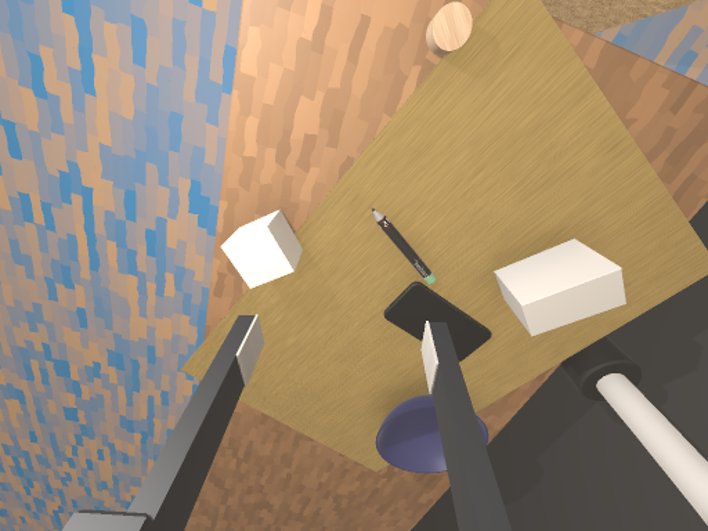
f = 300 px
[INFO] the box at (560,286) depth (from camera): 322 mm.
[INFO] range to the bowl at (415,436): 547 mm.
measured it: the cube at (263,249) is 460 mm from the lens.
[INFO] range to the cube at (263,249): 460 mm.
